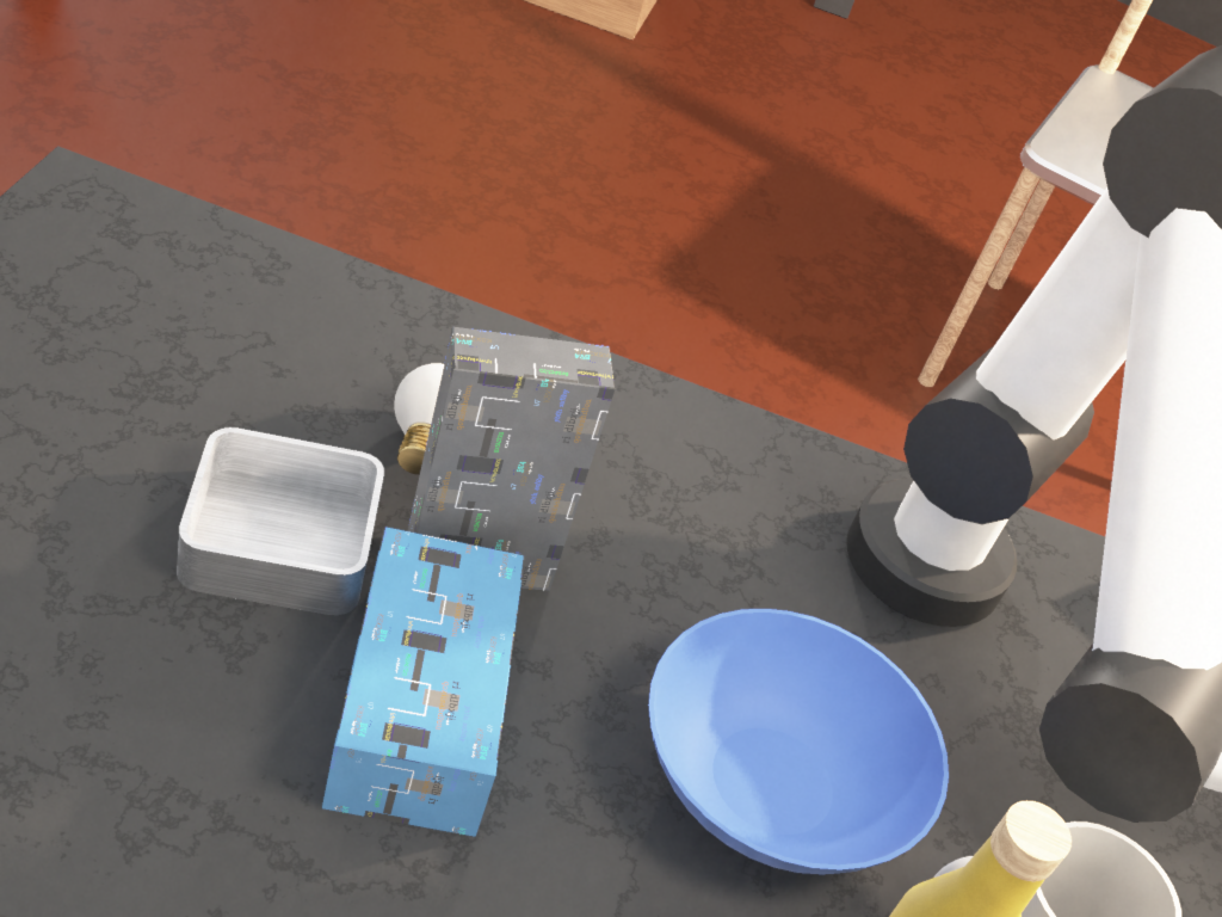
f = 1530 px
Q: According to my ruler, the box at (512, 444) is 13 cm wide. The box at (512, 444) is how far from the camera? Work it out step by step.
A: Real span ≈ 13.0 cm (as stated)
Edge pixels: (429, 437), (587, 472)
Apparent span = √((587 − 429)² + (472 − 437)²) = 162 px
Depth = focal length × real span / apparent span = 1530 × 13.0 / 162 = 122.8 cm
